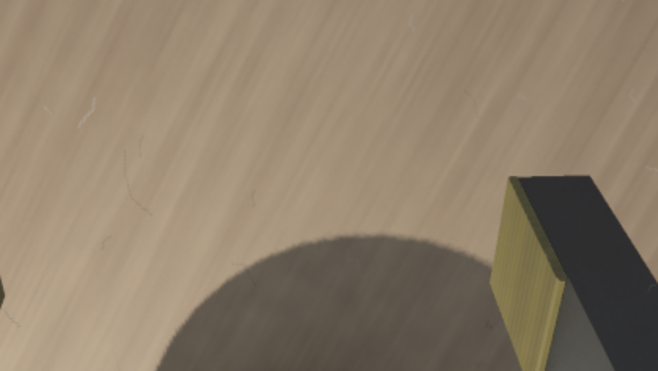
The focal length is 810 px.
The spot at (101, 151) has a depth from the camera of 22.7 centimetres.
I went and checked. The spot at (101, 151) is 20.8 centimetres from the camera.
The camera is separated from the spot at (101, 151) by 20.8 centimetres.
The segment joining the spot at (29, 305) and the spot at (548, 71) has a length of 14.9 centimetres.
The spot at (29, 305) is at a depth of 21.6 centimetres.
